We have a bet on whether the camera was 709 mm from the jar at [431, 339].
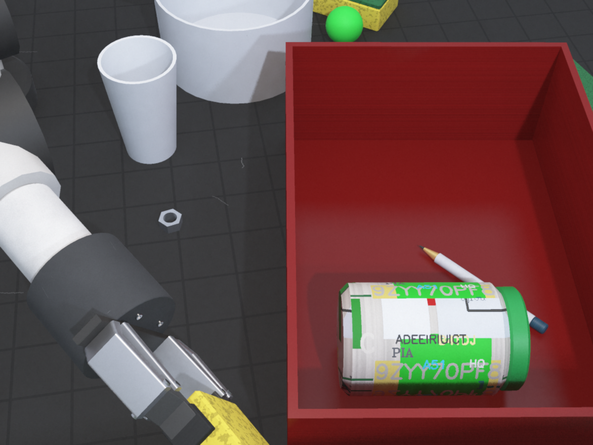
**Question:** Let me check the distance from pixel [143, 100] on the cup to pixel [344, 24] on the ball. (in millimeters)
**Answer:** 281 mm.

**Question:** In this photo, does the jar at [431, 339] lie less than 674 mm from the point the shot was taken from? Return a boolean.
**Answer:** True

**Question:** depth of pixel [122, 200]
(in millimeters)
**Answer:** 781 mm.

